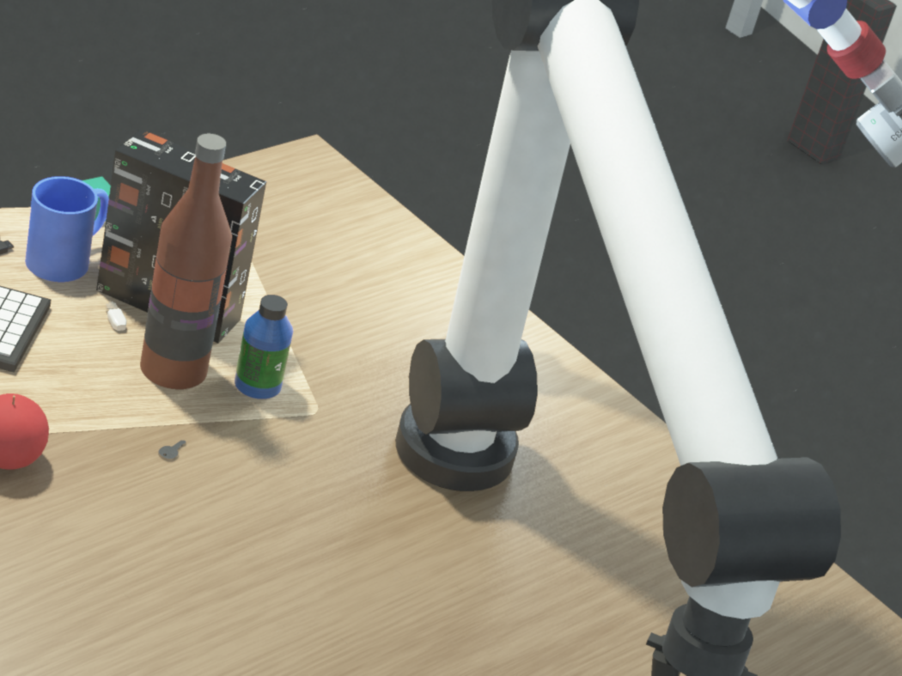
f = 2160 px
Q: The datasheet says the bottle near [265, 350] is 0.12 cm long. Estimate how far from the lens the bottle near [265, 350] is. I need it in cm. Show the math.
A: 0.12 cm can't be right, so I'll go by the picture.
Real size: about 12.3 cm
Endpoints: (255, 398), (275, 294)
Size in pixels = sqrt((275 - 255)^2 + (398 - 294)^2) = 106 px
Distance from the camera = focal length * real size / size in pixels = 2160 * 12.3 / 106 = 250.6 cm
